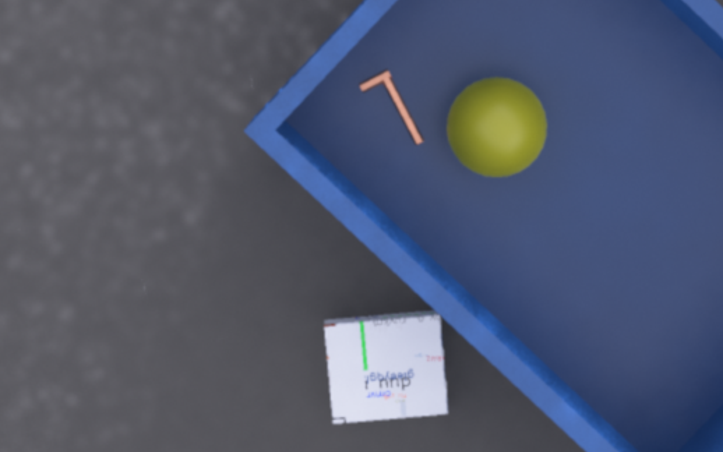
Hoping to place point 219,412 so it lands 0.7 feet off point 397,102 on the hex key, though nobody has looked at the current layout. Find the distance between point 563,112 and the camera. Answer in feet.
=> 6.9 feet.
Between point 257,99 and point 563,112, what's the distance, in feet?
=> 0.7 feet.
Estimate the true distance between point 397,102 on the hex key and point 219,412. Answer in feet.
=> 0.8 feet.
